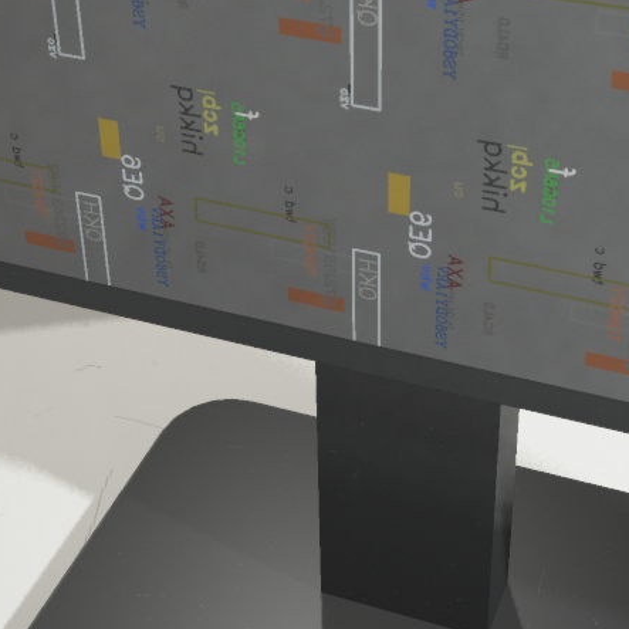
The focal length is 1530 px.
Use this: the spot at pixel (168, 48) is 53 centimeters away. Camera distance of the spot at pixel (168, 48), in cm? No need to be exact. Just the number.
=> 53
